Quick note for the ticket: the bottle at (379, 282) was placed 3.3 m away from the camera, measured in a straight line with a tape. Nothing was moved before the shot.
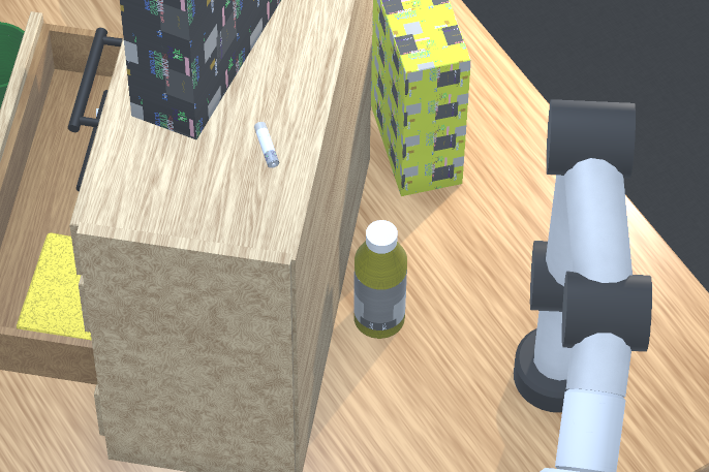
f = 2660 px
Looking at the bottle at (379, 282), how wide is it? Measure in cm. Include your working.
Depth ≈ 330.0 cm (given)
Opposite edges: (355, 278), (406, 280)
Size in the image = √((406 − 355)² + (280 − 278)²) = 51 px
Physical size = depth × size in the image / focal length = 330.0 × 51 / 2660 = 6.3 cm
